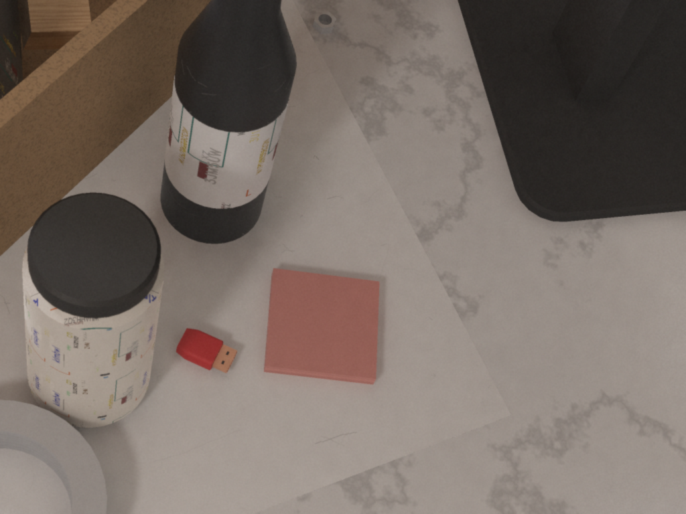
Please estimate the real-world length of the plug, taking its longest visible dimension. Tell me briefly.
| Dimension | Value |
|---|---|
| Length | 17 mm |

17 mm, going by the figure you gave.

